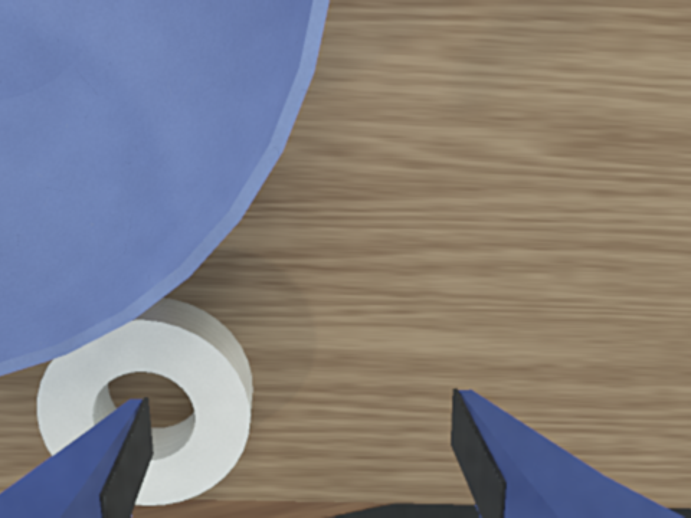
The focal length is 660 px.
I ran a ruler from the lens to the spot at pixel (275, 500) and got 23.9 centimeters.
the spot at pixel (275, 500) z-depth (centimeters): 23.9
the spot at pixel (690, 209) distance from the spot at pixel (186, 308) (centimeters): 16.3
